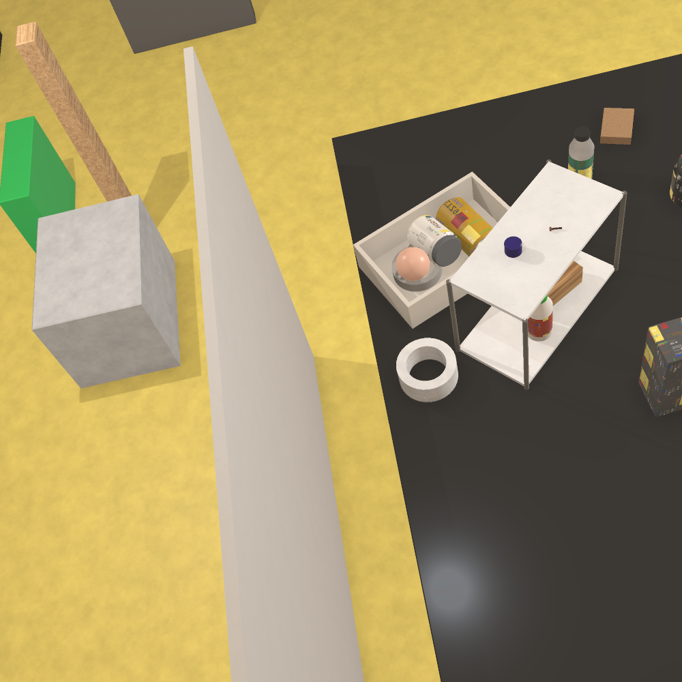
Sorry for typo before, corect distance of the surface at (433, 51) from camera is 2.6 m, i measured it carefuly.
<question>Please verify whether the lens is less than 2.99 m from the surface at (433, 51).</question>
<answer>yes</answer>
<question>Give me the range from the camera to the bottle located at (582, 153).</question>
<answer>about 1.34 m</answer>
